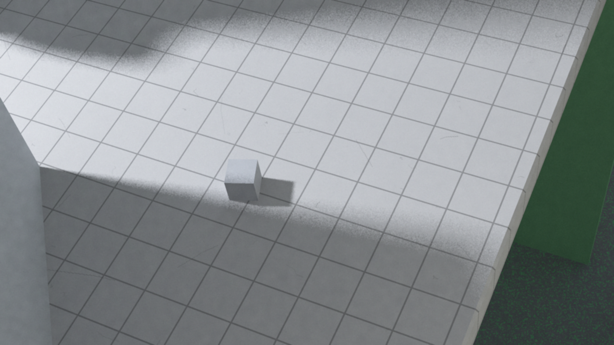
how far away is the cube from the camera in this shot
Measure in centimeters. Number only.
57.9
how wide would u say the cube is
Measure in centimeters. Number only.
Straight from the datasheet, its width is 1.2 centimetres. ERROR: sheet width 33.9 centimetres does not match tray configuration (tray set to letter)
1.2
